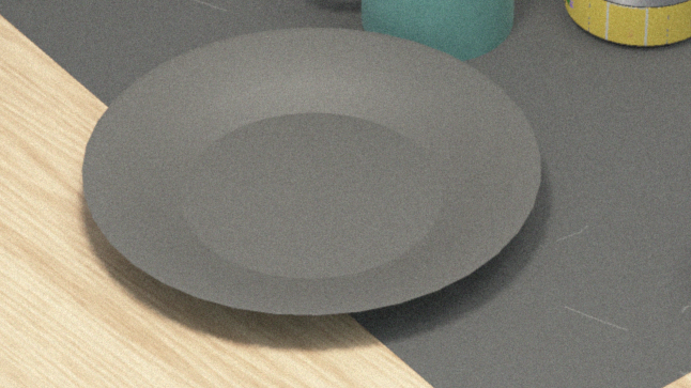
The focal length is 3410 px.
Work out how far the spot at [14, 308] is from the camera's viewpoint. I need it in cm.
170 centimetres
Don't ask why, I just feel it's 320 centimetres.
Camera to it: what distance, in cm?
170 centimetres
